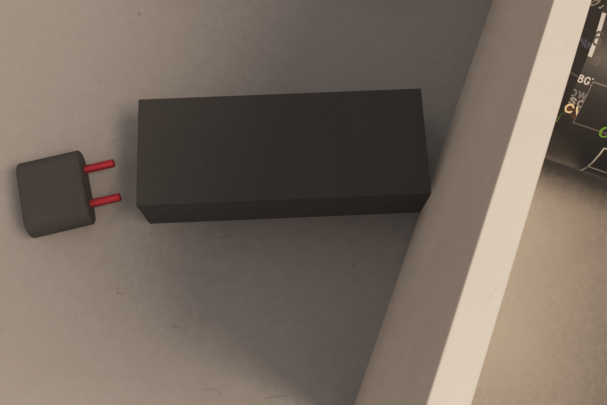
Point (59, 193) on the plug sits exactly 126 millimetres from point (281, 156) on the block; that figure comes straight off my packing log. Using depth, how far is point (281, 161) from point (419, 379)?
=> around 226 millimetres
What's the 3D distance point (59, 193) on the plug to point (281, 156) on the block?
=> 126 millimetres
